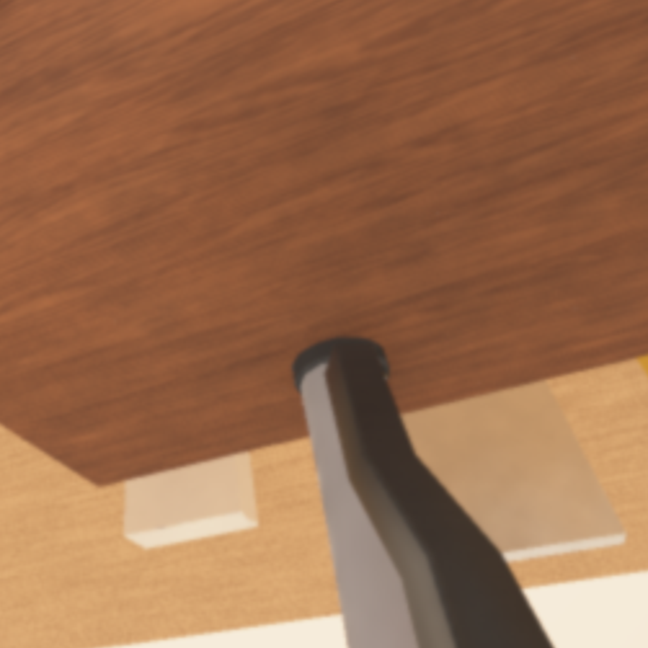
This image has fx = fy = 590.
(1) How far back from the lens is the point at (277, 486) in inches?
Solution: 96.7
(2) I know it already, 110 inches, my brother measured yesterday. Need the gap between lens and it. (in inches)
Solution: 110
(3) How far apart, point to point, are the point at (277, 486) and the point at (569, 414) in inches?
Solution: 47
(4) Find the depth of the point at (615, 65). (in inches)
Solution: 17.4
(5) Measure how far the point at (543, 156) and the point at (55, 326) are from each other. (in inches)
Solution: 17.7
